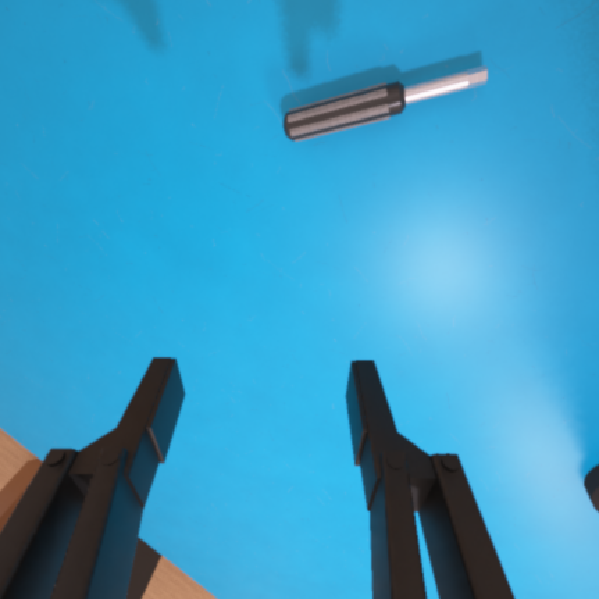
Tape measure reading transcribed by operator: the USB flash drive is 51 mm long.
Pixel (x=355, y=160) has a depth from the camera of 246 mm.
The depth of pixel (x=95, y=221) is 322 mm.
